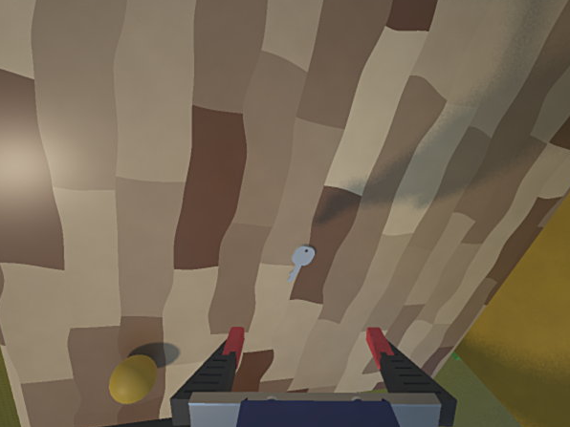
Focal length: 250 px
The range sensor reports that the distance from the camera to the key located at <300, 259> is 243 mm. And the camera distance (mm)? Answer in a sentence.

That's given as 243 mm.

